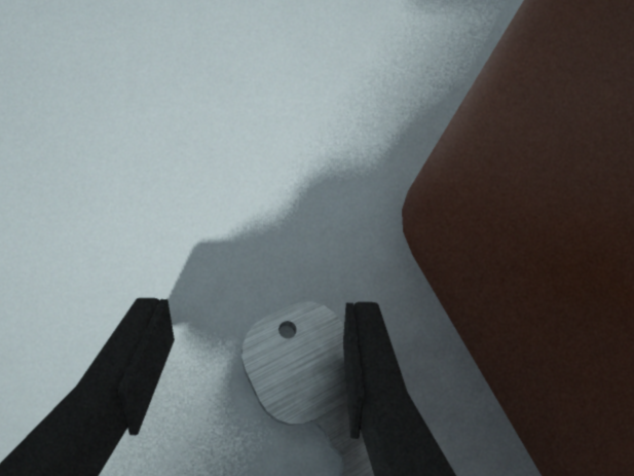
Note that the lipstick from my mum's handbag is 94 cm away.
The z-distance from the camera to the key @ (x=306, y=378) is 9.5 cm.
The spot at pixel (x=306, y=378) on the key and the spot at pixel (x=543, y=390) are 4.7 cm apart.
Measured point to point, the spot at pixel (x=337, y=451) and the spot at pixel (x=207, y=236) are 5.7 cm apart.
